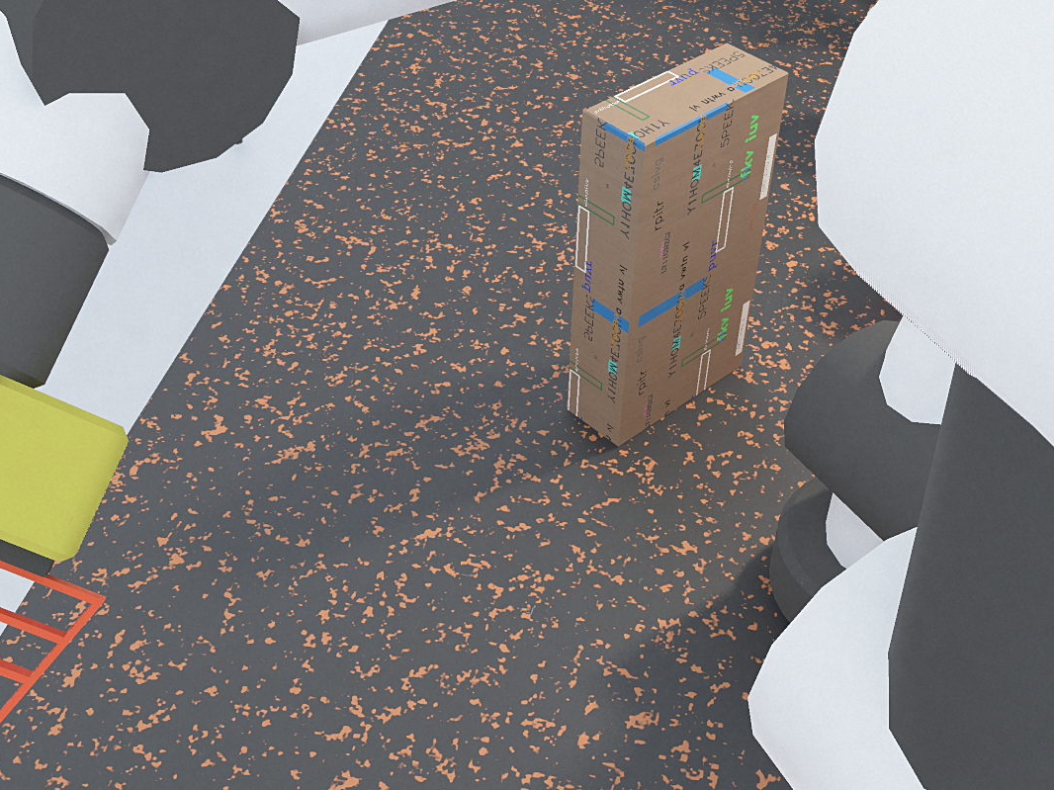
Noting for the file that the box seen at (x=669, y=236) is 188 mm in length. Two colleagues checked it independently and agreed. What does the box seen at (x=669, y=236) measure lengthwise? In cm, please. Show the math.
True size ≈ 18.8 cm (as stated)
There's nothing to calculate: the length is 18.8 cm.
